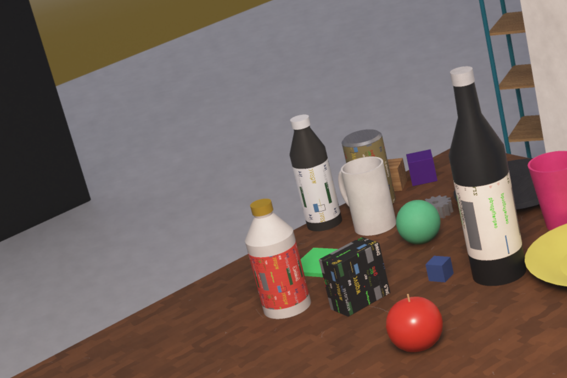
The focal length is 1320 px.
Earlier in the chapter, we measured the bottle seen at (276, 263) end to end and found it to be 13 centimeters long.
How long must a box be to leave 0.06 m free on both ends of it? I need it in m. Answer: 0.25 m
